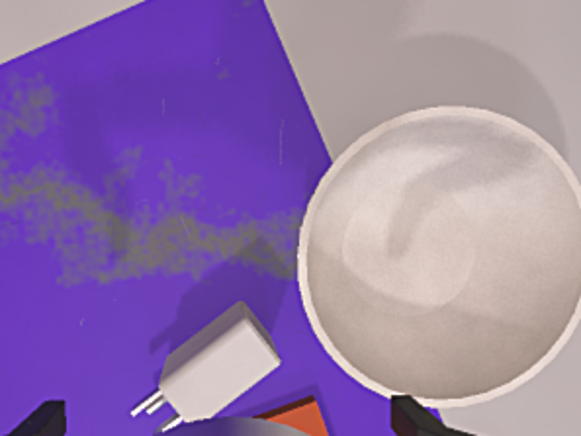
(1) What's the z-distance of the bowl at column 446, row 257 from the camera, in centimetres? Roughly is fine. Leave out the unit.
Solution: 20
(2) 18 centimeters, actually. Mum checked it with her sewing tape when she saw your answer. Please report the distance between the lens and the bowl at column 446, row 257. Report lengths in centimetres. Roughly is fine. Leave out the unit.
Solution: 18
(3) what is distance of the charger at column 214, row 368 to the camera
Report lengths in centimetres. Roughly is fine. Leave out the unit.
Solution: 14
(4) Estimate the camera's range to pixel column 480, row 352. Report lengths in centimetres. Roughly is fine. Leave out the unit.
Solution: 17
